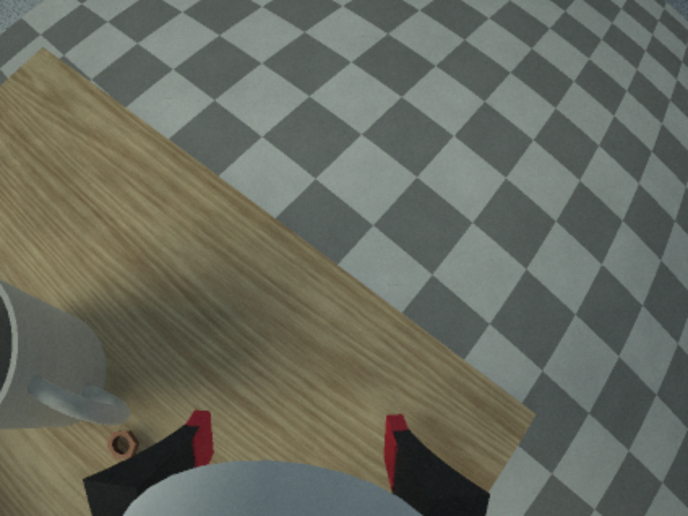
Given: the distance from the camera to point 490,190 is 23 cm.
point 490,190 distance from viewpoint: 23 cm
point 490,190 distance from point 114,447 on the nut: 21.8 cm
